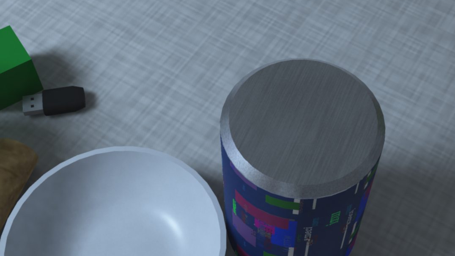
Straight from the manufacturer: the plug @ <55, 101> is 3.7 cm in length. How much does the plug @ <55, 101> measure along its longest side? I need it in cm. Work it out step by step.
Real span = 3.7 cm, as given
No estimate is needed, so the answer is 3.7 cm.
